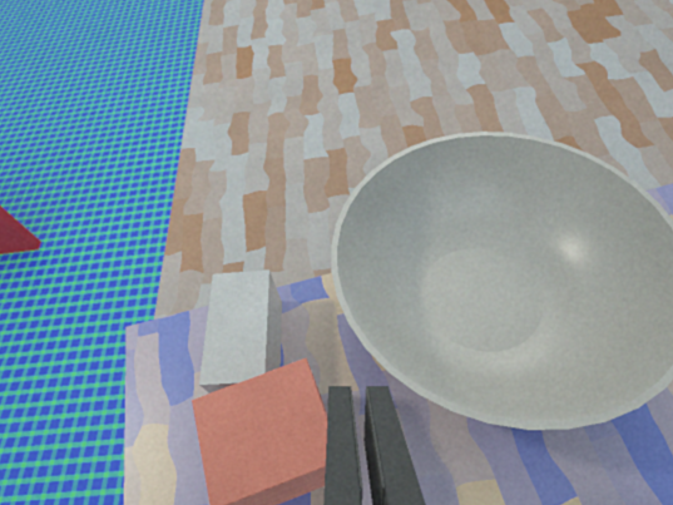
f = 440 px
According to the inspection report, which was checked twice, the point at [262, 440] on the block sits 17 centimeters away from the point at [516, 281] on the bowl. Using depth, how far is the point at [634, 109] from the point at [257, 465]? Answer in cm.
roughly 35.5 centimeters

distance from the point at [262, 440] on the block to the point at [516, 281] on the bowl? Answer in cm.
17 centimeters

